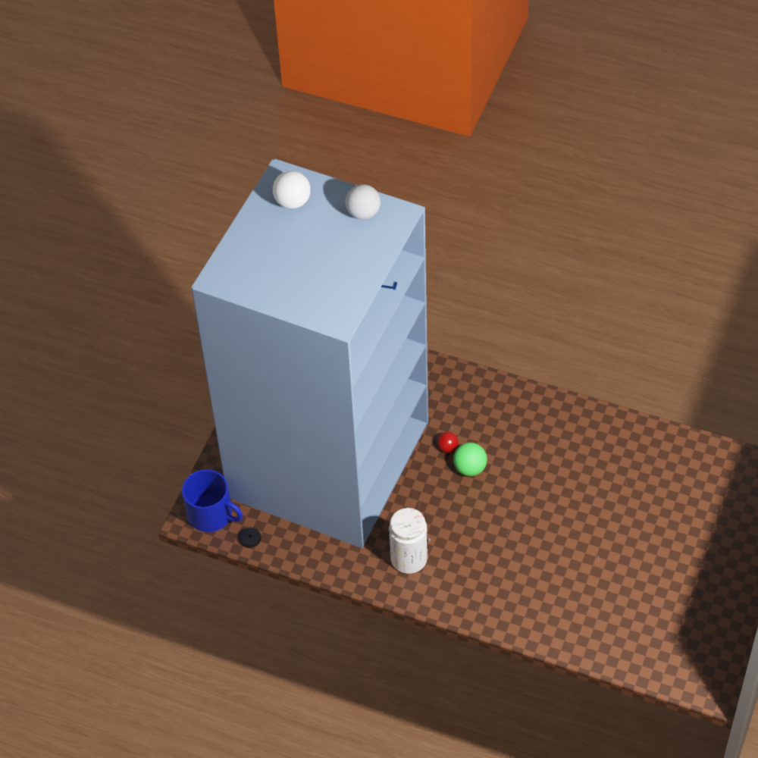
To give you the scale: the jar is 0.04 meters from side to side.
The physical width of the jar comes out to 0.04 meters.
